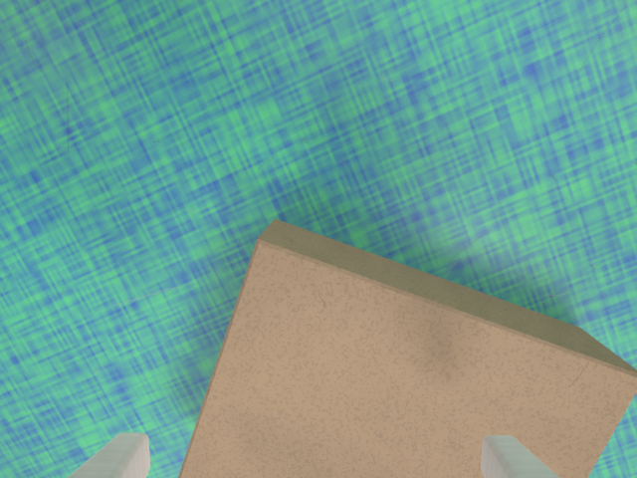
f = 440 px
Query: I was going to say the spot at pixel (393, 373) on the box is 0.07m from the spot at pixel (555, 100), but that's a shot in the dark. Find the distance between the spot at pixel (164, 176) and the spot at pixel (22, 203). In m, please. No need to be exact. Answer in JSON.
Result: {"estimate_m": 0.05}
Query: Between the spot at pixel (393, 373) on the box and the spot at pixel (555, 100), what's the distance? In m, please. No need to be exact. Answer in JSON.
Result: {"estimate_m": 0.09}
